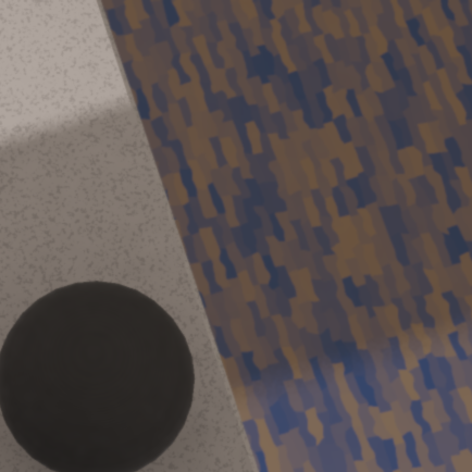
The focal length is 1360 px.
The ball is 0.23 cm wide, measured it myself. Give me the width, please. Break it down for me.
0.23 cm can't be right, so I'll go by the picture.
Distance ≈ 44.2 cm
Edges: (25, 450), (165, 310)
Size in the image = √((165 - 25)² + (450 - 310)²) = 198 px
True size = distance · size in the image / focal length = 44.2 · 198 / 1360 = 6.4 cm
